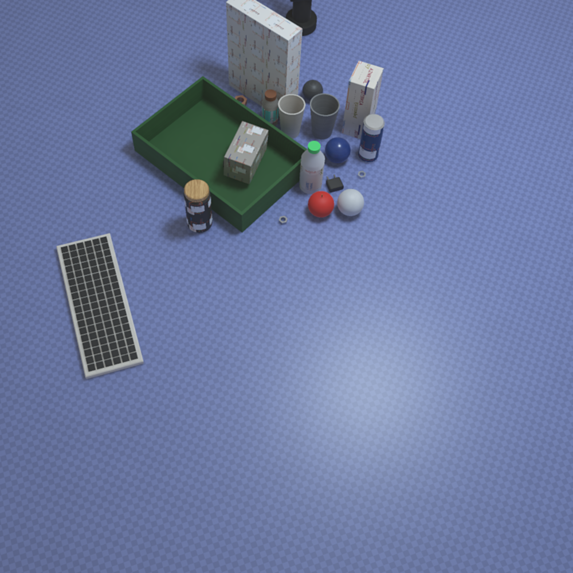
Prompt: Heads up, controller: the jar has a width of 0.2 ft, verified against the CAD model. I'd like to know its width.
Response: 0.2 ft

